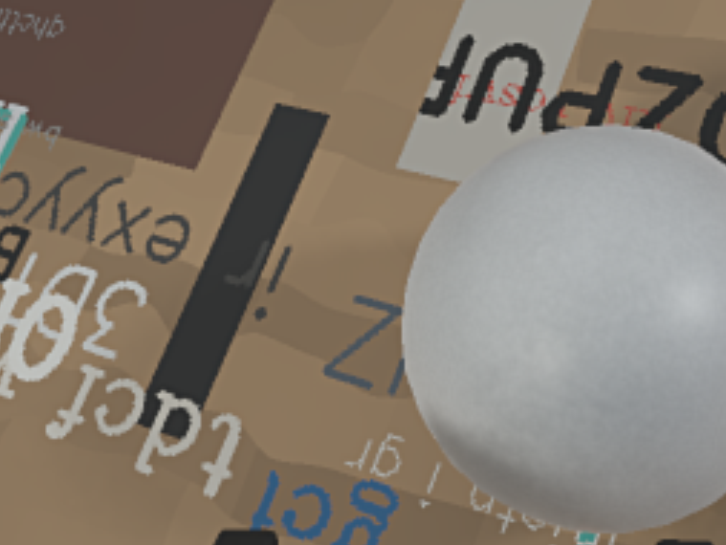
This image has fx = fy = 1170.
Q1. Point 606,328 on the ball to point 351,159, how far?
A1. 100 mm.

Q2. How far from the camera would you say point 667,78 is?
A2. 203 mm.

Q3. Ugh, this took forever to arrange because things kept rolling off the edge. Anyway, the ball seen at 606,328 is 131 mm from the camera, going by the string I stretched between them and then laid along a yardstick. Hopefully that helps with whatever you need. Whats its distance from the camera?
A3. 131 mm.

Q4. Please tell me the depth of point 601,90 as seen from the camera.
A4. 202 mm.

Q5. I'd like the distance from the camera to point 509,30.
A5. 215 mm.

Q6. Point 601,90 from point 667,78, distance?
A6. 12 mm.

